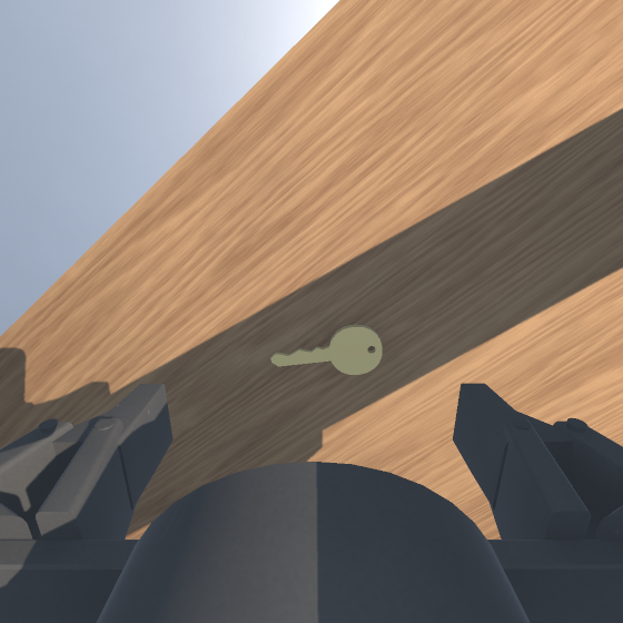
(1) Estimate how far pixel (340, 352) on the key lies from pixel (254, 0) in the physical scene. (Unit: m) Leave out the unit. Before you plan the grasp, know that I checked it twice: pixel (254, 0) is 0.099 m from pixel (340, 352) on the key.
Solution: 0.099
